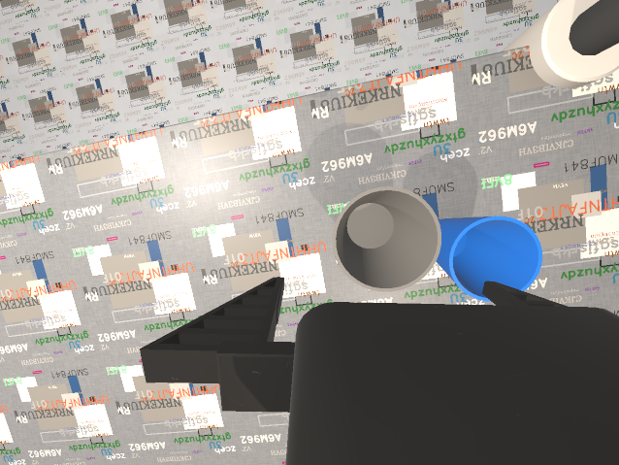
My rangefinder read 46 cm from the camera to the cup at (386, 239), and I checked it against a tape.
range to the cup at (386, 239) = 46 cm
